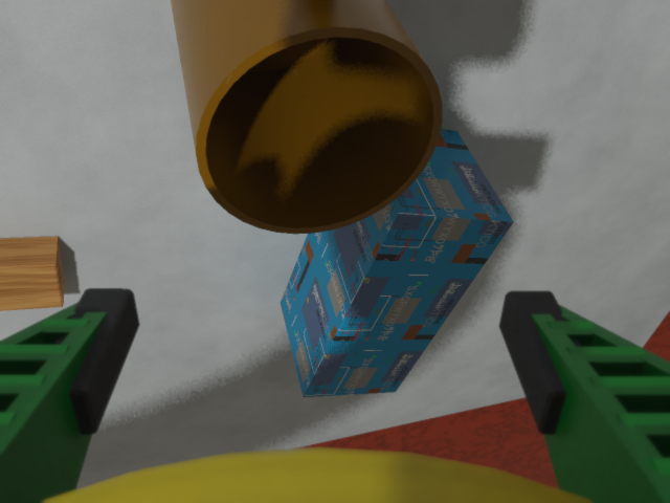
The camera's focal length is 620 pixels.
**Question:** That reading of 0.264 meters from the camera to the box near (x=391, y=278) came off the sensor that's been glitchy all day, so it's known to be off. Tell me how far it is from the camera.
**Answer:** 0.318 meters.

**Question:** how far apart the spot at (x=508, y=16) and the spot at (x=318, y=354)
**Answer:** 0.211 meters.

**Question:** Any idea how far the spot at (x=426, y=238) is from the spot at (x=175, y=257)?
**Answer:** 0.162 meters.

